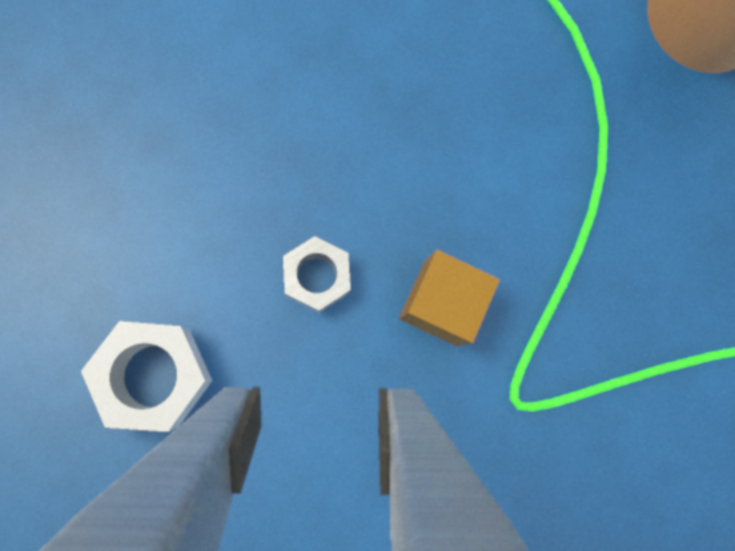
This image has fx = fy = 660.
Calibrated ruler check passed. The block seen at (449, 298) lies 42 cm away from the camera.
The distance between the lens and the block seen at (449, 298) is 42 cm.
